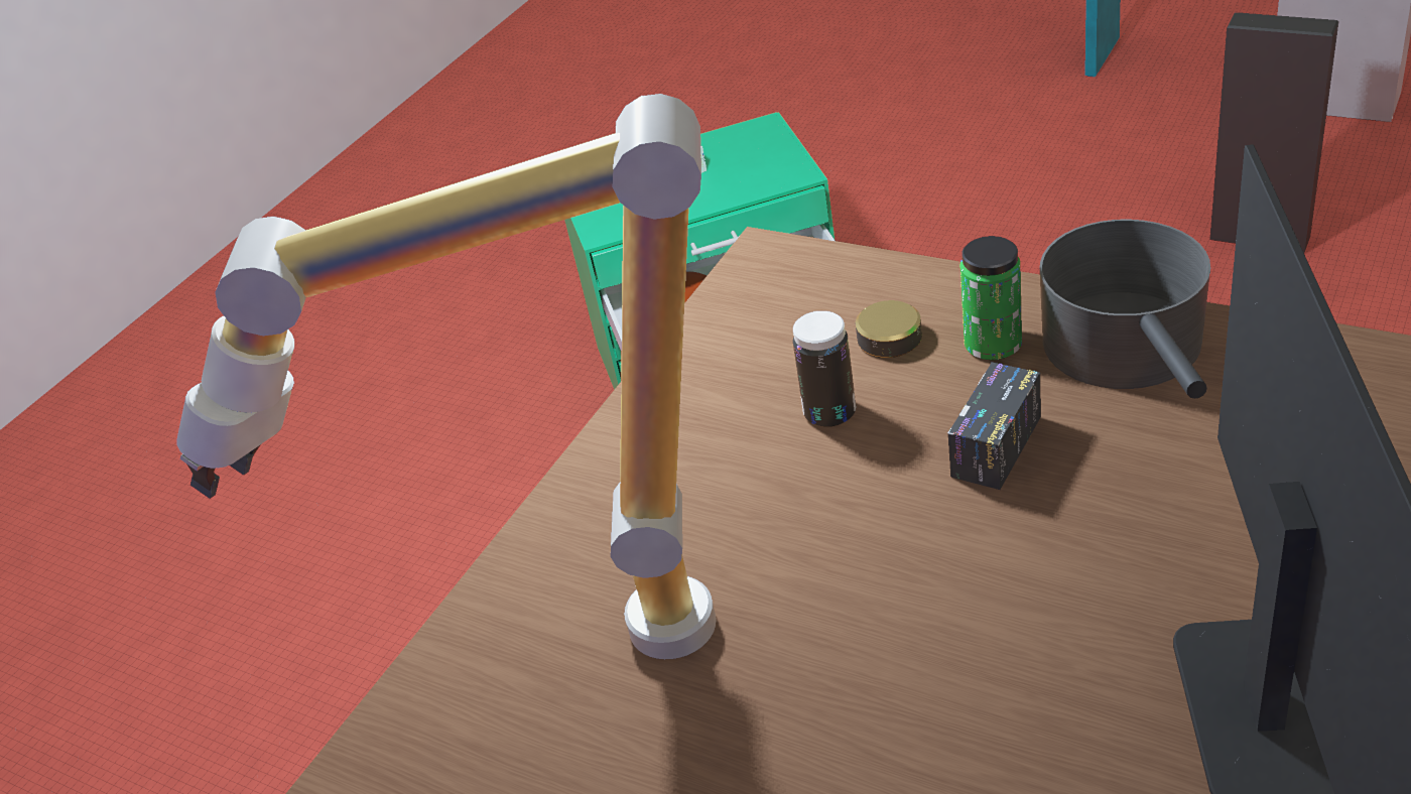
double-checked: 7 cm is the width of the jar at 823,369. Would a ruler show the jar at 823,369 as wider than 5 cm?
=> Yes.
